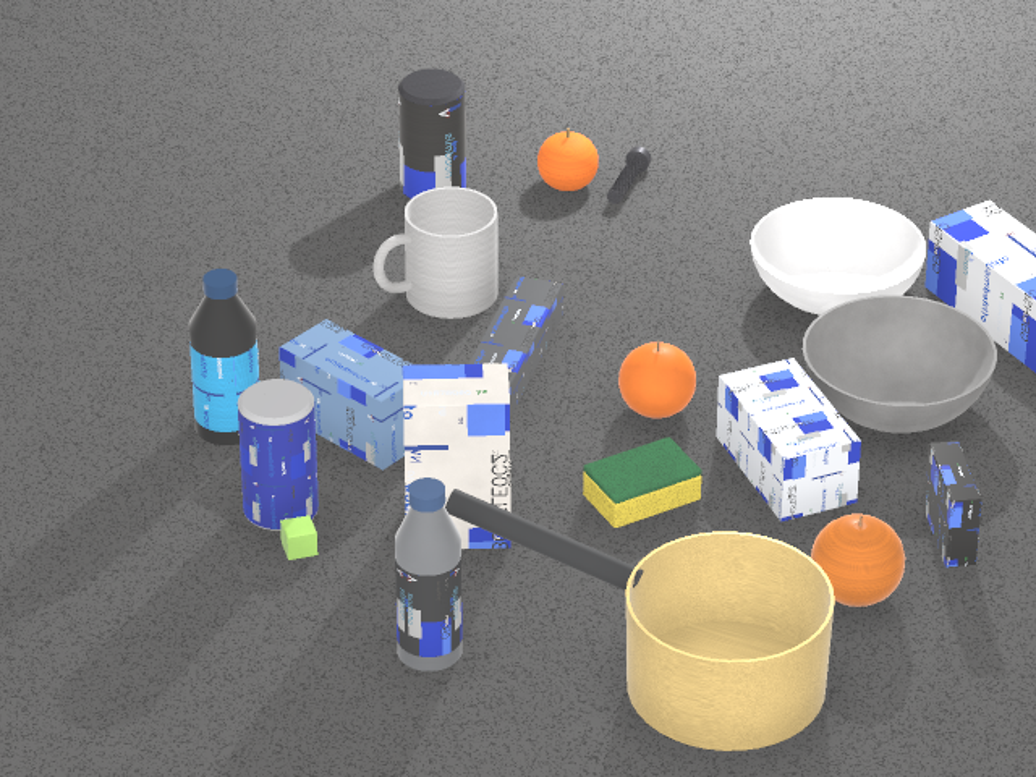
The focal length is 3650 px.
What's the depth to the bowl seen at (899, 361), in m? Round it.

around 3.4 m

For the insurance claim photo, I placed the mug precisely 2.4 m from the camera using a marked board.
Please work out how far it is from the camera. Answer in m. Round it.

2.4 m

